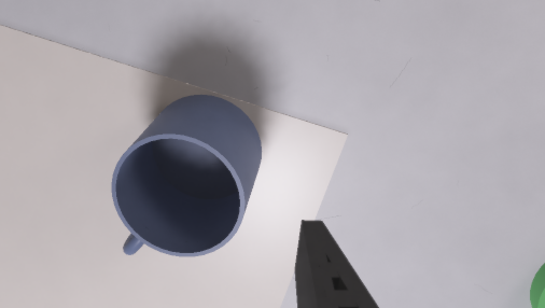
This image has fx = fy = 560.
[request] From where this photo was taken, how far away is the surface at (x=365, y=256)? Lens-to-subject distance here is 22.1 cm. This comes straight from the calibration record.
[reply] 22.1 cm
